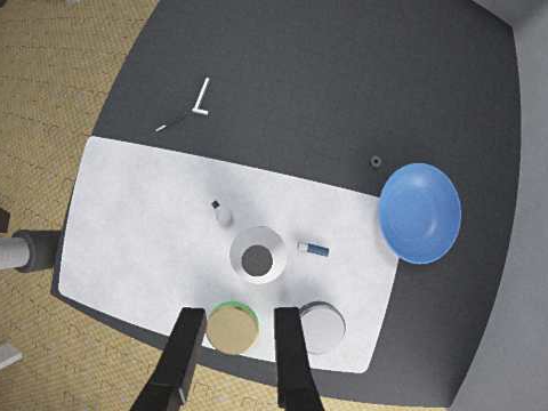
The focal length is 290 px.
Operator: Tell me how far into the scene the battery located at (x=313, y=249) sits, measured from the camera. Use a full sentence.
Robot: The depth of the battery located at (x=313, y=249) is 0.45 m.
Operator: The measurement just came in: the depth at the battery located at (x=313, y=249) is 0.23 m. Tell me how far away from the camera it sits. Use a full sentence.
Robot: The battery located at (x=313, y=249) is at a depth of 0.23 m.
